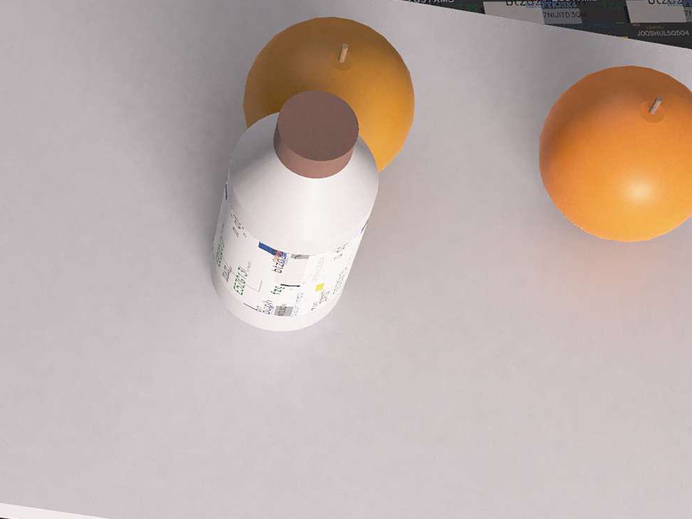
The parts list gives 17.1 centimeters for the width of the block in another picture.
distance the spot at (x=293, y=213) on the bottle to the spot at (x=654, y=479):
19.6 centimeters
